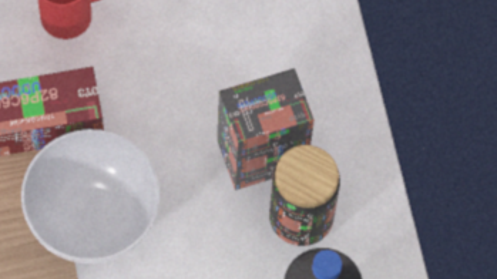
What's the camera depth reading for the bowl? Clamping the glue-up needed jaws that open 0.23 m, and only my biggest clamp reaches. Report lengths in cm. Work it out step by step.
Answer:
Physical size ≈ 16.4 cm
Endpoints: (22, 196), (158, 196)
Size in the image = 158 - 22 = 136 px
Focal length ≈ 2330 px
Distance = focal length · physical size / size in the image = 2330 · 16.4 / 136 = 281.0 cm
